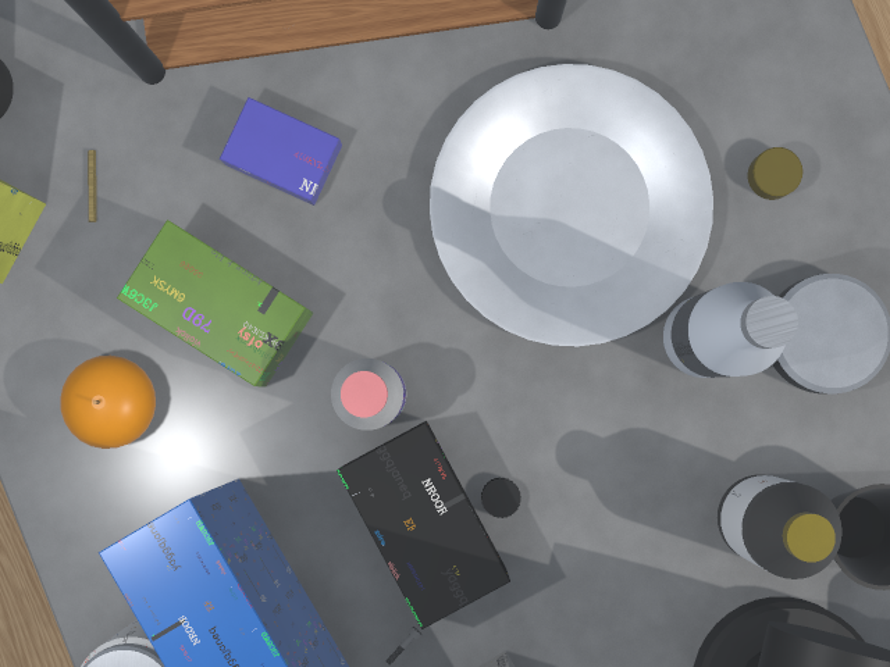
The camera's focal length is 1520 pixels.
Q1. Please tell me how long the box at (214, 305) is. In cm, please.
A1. 11.8 cm.

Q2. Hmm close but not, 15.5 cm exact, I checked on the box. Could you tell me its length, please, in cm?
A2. 15.5 cm.

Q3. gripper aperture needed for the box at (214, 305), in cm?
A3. 8.2 cm.

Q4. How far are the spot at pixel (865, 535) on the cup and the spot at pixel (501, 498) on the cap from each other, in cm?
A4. 34.7 cm.

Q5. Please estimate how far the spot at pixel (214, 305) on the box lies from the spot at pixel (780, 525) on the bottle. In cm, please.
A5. 53.1 cm.

